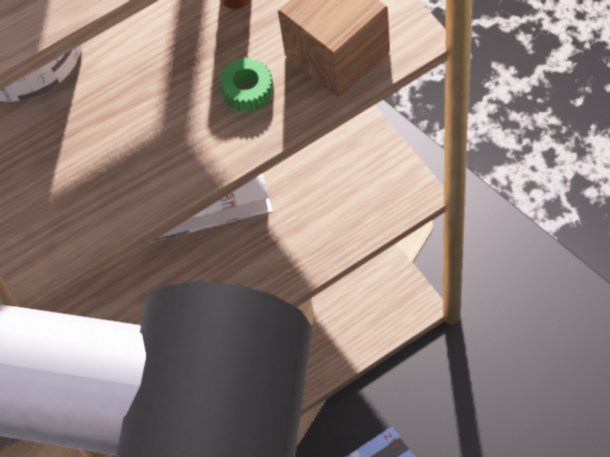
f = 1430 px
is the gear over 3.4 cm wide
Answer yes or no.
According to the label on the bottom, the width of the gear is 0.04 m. Yes
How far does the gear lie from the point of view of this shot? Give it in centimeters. 112.8 cm.
